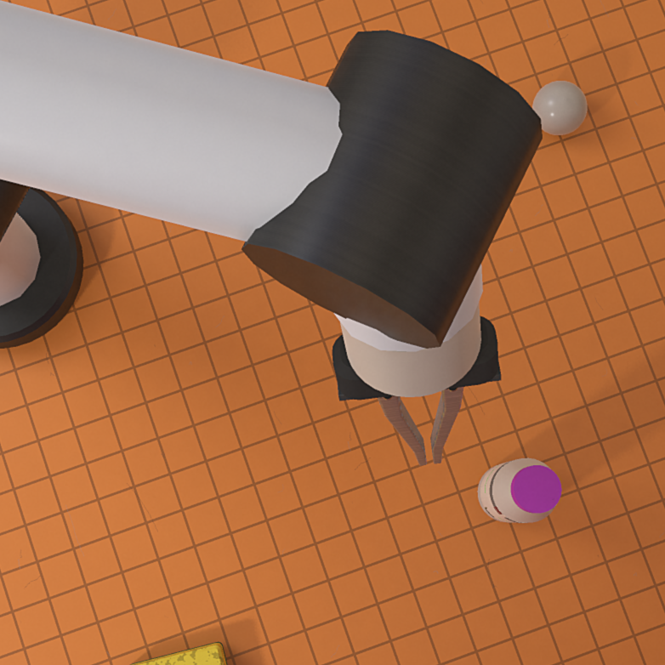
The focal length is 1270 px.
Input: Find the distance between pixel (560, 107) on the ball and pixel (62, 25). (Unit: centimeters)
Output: 49.4 centimetres.
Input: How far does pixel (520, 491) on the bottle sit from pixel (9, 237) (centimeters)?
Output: 36.4 centimetres.
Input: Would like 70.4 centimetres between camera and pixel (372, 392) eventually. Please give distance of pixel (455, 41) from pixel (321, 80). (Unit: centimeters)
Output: 10.6 centimetres.
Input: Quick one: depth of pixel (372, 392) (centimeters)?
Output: 65.1 centimetres.
